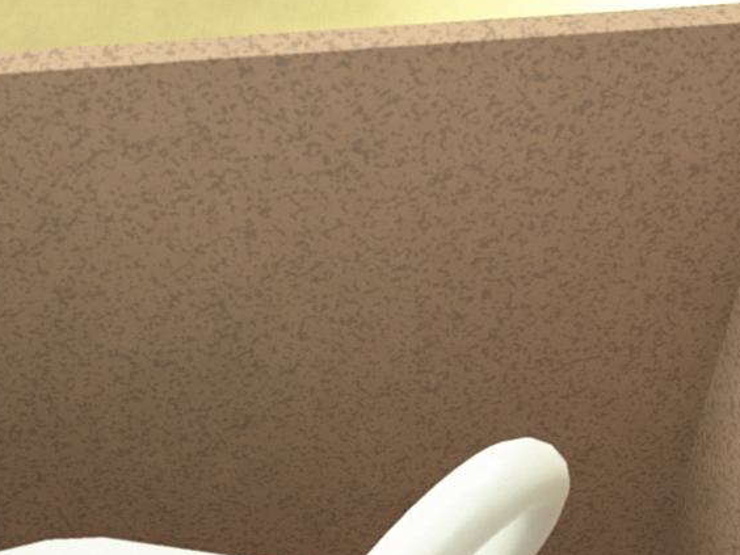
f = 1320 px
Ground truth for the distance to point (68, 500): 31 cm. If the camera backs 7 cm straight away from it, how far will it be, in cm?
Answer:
38 cm
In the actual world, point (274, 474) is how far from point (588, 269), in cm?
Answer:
9.1 cm
